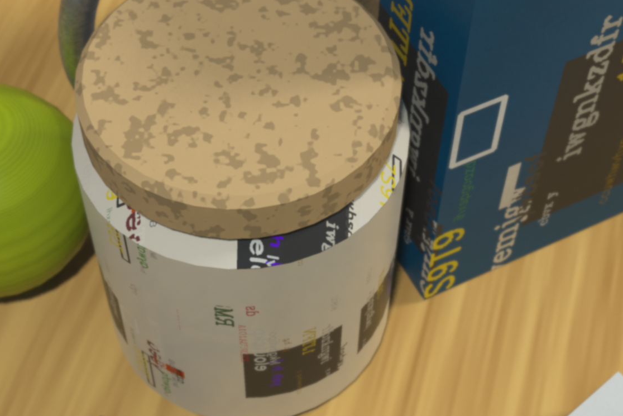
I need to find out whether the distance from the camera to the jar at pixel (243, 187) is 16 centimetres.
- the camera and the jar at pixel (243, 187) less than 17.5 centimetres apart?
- Nope
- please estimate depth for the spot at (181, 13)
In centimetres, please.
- 27.9 centimetres
